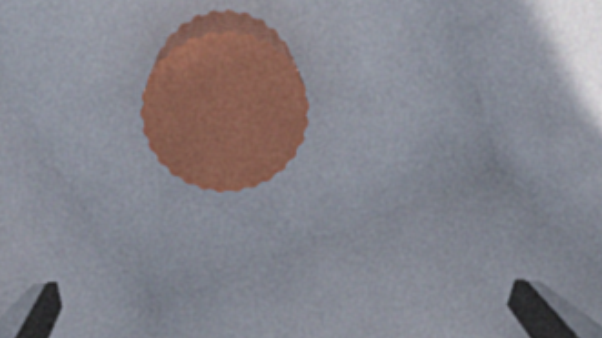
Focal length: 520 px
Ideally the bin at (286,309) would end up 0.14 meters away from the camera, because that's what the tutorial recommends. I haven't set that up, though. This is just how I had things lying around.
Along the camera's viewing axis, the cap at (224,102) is 0.118 meters out.
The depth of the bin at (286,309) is 0.146 meters.
